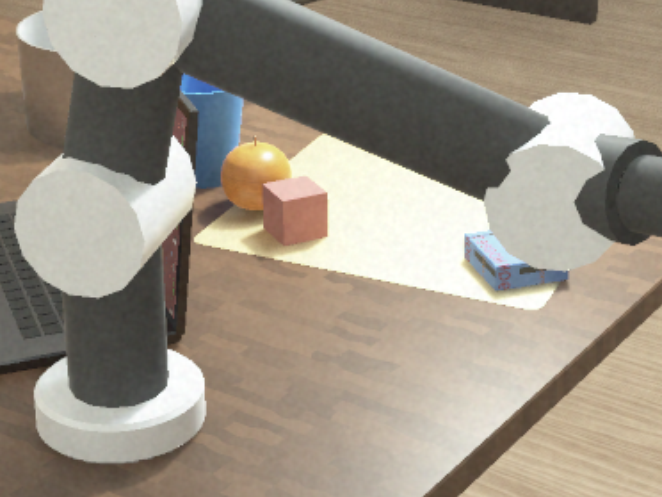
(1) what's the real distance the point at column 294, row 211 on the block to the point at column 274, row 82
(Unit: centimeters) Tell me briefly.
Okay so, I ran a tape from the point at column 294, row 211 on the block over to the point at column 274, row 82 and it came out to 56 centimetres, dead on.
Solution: It's 56cm, as stated.
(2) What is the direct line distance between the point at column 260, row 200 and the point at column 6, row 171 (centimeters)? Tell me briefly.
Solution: 39.2cm
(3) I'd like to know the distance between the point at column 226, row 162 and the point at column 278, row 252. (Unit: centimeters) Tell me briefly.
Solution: 15.6cm
